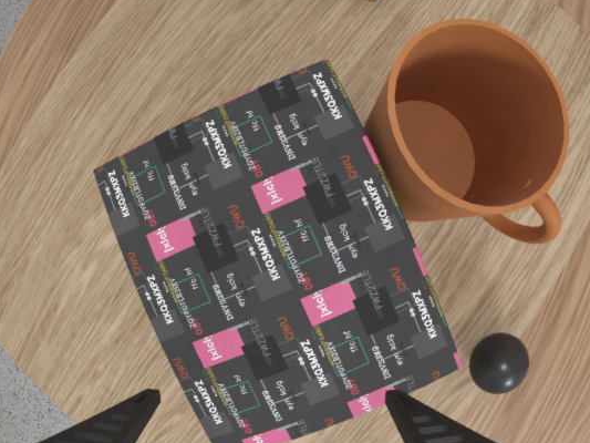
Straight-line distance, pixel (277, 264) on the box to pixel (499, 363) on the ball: 16 centimetres.
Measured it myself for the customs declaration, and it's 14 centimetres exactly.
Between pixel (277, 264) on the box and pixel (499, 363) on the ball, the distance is 14 centimetres.
